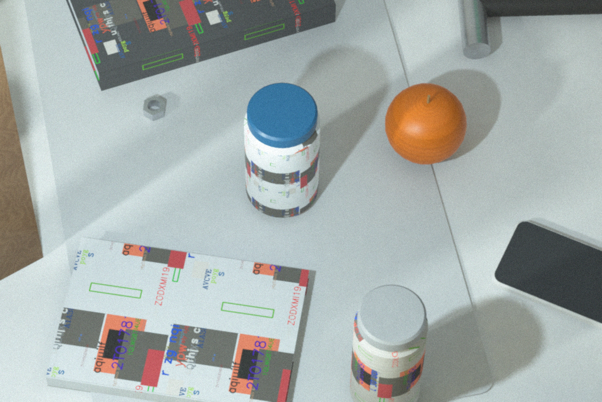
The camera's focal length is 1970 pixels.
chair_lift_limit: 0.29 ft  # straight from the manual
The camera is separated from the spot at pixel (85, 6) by 6.2 ft.
